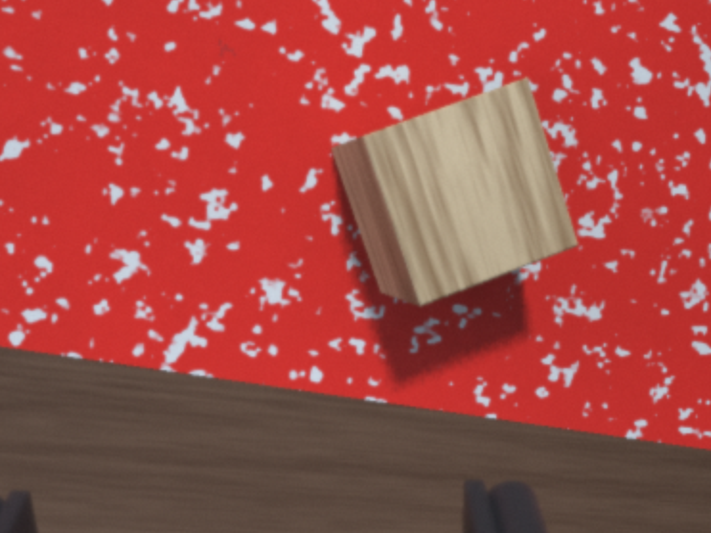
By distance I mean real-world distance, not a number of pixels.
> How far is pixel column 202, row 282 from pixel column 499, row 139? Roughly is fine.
0.08 metres
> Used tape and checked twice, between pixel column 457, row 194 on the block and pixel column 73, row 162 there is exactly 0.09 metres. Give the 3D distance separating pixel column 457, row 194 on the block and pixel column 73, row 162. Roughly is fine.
0.09 metres
